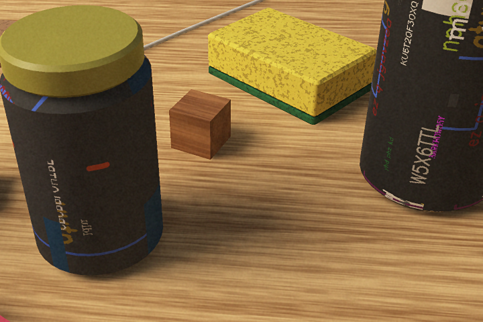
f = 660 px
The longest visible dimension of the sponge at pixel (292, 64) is 12 cm.
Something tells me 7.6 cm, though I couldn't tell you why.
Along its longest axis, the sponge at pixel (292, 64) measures 12 cm.
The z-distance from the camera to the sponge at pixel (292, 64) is 44.2 cm.
